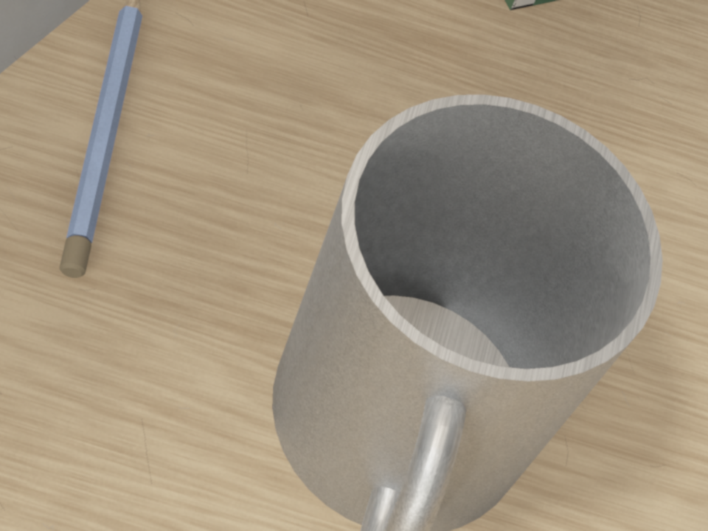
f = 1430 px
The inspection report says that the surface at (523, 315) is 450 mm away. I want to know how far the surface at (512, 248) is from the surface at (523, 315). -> 26 mm
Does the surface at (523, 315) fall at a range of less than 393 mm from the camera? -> No
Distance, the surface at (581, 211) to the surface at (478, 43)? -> It comes to 158 mm.
